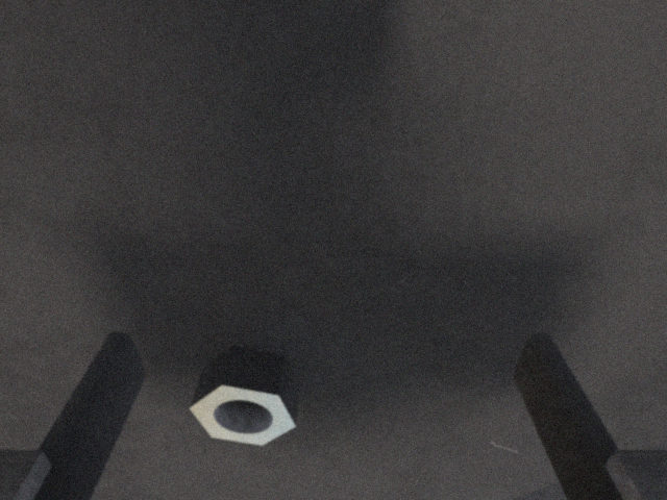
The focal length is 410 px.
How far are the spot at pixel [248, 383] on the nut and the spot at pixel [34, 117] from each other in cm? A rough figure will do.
9 cm
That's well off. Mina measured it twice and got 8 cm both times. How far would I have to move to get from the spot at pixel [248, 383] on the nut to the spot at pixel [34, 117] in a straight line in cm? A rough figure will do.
8 cm
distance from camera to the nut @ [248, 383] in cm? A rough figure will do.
11 cm
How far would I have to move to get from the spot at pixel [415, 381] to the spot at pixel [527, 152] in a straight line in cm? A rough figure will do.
8 cm
